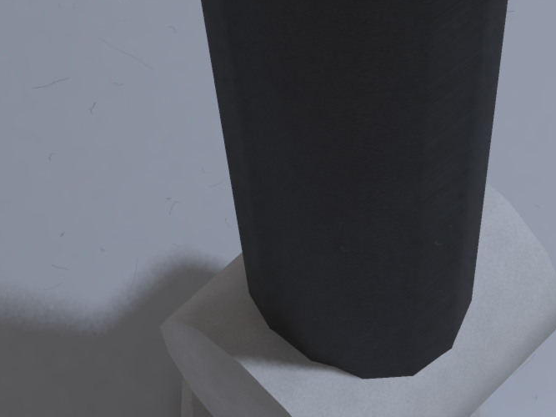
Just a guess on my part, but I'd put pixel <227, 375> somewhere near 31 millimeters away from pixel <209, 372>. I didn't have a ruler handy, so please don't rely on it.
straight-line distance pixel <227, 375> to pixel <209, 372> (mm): 18
